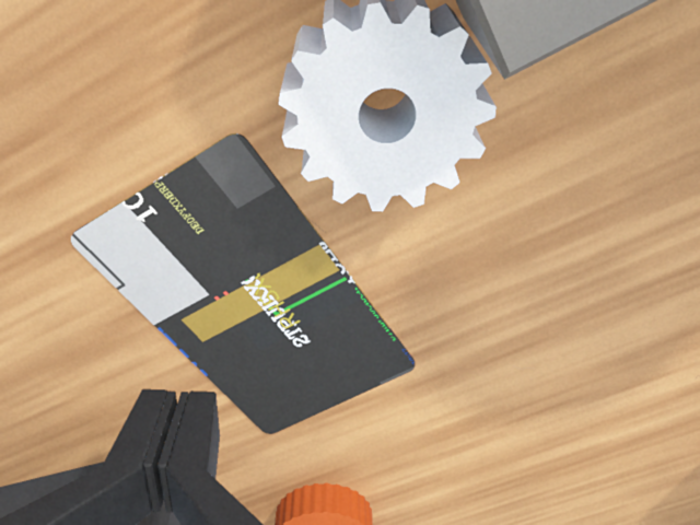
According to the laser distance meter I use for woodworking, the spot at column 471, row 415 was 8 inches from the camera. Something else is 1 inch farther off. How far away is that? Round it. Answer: It works out to 9 inches.
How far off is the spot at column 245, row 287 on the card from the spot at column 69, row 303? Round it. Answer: I get 2 inches.
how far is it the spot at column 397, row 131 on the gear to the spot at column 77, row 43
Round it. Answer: It comes to 3 inches.
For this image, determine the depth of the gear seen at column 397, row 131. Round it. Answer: 5 inches from the camera.
